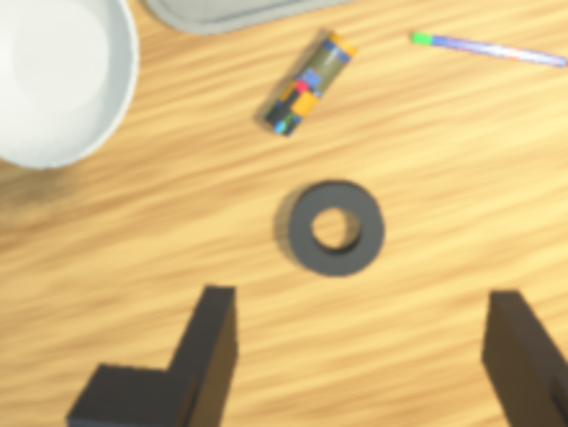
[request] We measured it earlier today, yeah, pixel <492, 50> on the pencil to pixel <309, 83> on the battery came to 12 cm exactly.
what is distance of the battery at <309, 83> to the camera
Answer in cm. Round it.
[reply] 37 cm
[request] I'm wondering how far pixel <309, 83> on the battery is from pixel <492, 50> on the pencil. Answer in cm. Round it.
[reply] 12 cm
